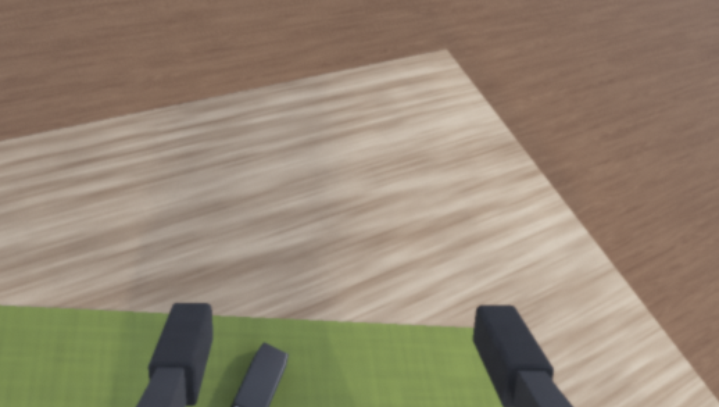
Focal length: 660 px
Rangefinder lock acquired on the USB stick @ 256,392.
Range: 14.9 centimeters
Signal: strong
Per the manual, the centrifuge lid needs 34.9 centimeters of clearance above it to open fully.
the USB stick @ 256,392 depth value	14.9 centimeters
